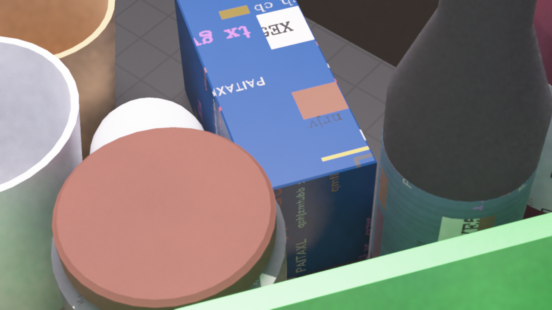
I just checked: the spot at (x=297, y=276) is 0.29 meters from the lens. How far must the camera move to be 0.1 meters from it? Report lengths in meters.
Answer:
0.19 meters
